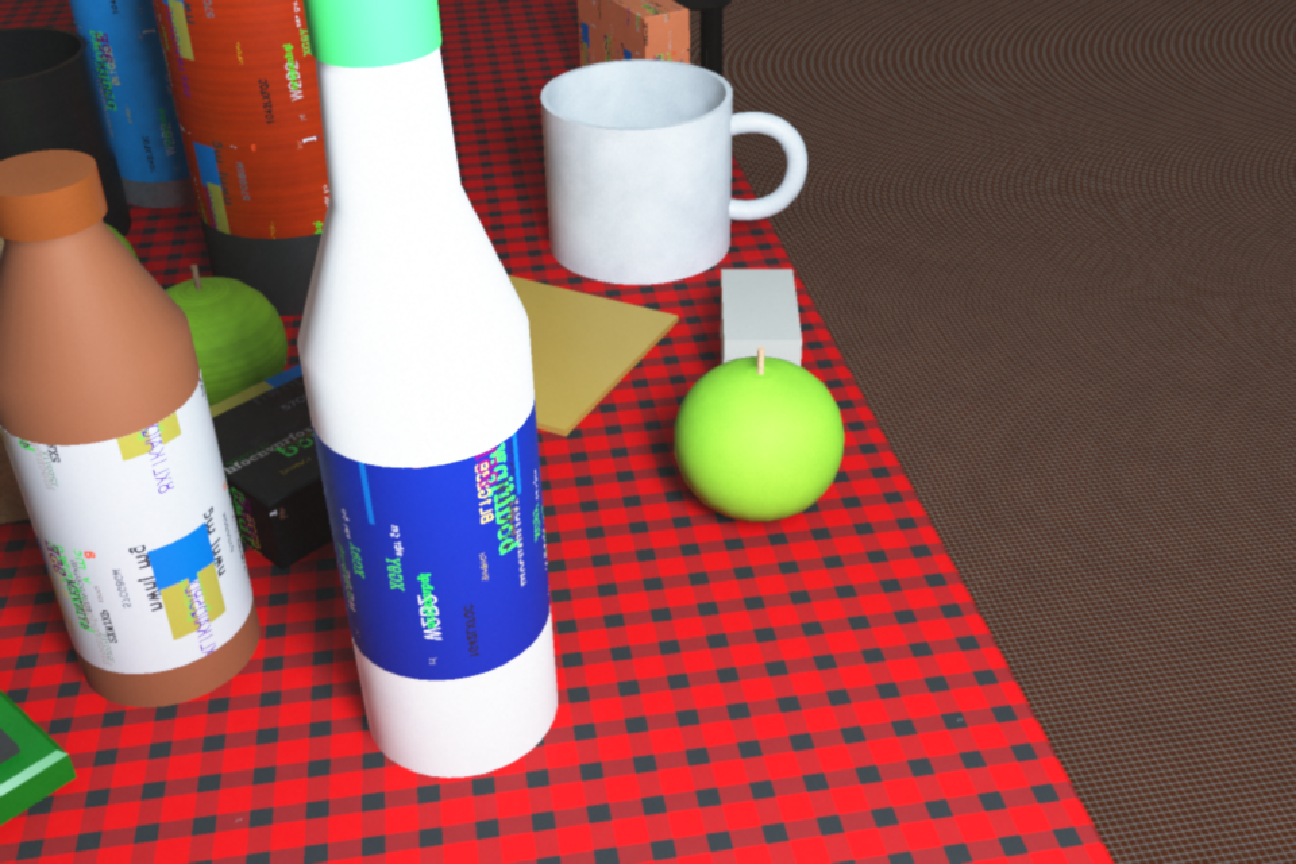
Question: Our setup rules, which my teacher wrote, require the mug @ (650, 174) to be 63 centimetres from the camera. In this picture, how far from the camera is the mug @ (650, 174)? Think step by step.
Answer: Real size ≈ 12.5 cm
Edge pixels: (545, 178), (807, 160)
Size in the image = √((807 - 545)² + (178 - 160)²) = 263 px
Focal length ≈ 1410 px
Depth = focal length · real size / size in the image = 1410 · 12.5 / 263 = 67.0 cm
